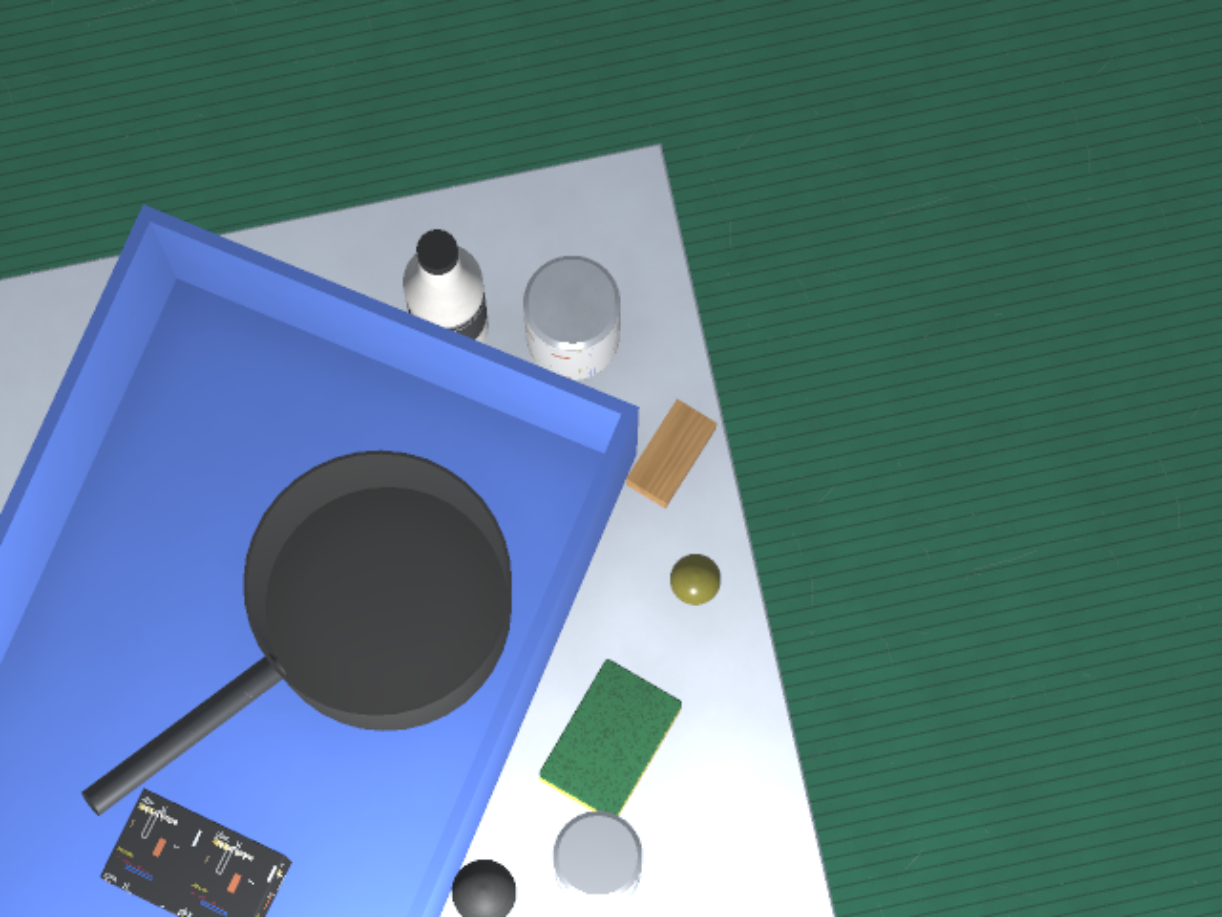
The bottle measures 0.06 meters across.
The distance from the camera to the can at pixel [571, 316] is 2.62 meters.
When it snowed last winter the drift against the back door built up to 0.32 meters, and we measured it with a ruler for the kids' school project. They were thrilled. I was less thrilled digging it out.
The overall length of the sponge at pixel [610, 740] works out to 0.11 meters.
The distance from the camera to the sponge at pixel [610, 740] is 2.64 meters.
